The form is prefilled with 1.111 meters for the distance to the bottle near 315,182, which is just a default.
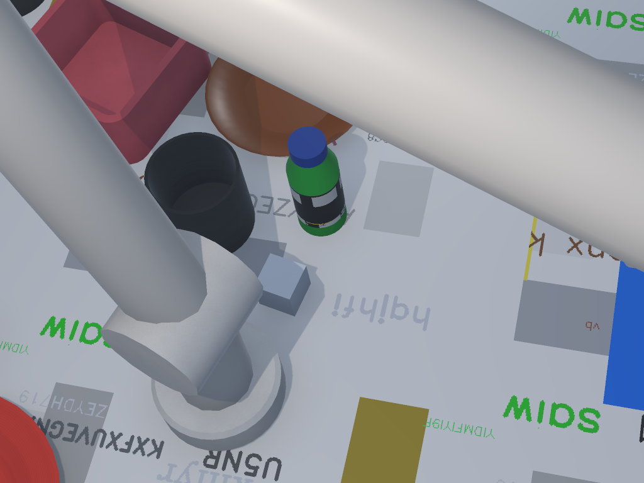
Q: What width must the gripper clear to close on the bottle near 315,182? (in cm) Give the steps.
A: Depth ≈ 90.7 cm
Edges: (290, 187), (340, 175)
Size in pixels = √((340 - 290)² + (187 - 175)²) = 51 px
Focal length ≈ 1140 px
Physical size = depth · size in pixels / focal length = 90.7 · 51 / 1140 = 4.1 cm
